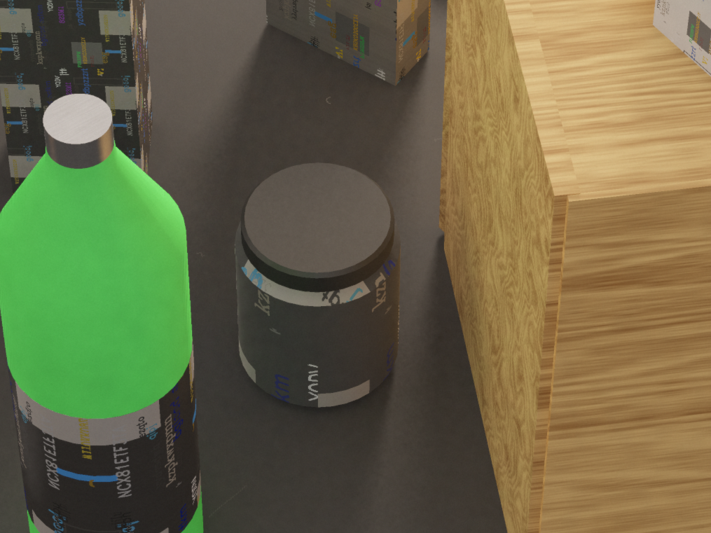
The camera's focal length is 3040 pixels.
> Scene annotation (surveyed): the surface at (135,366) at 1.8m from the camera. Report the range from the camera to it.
The distance from the camera to the surface at (135,366) is 1.8m.
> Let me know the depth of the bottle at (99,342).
In camera coordinates, the bottle at (99,342) has a depth of 1.77m.
